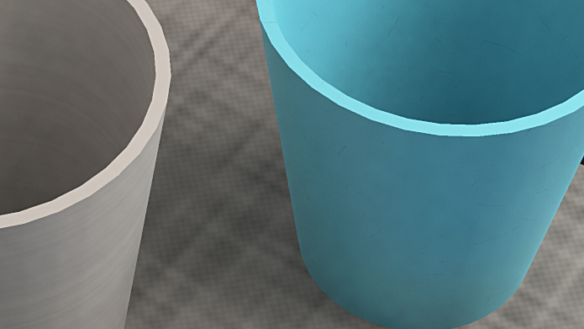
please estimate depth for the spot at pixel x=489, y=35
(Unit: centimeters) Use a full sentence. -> Along the camera's viewing axis, the spot at pixel x=489, y=35 is 45.6 centimetres out.
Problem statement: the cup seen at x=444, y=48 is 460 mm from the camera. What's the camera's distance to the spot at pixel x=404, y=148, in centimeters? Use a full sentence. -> Along the camera's viewing axis, the spot at pixel x=404, y=148 is 38.3 centimetres out.
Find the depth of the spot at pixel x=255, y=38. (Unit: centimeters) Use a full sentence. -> The range from the camera to the spot at pixel x=255, y=38 is 50.8 centimetres.
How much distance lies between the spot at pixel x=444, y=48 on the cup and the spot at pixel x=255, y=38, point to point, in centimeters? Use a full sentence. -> As the crow flies, the spot at pixel x=444, y=48 on the cup to the spot at pixel x=255, y=38 is 6.7 centimetres.
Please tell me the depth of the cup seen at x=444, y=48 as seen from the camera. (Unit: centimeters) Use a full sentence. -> The distance between the lens and the cup seen at x=444, y=48 is 46 centimetres.
